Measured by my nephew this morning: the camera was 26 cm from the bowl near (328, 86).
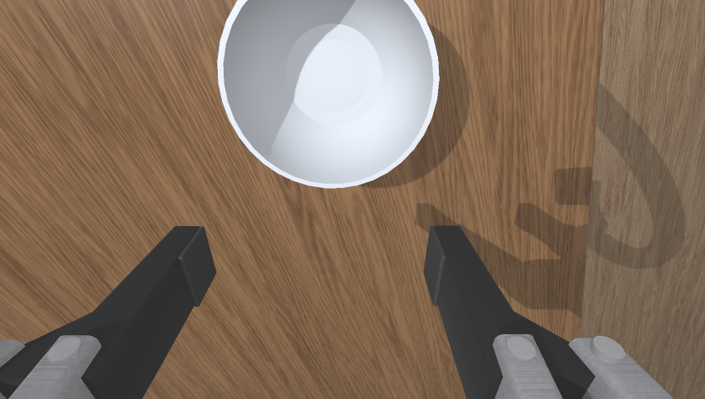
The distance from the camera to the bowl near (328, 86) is 26 cm.
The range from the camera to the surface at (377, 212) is 32.4 cm.
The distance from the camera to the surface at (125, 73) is 26.3 cm.
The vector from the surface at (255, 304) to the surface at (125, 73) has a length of 27.4 cm.
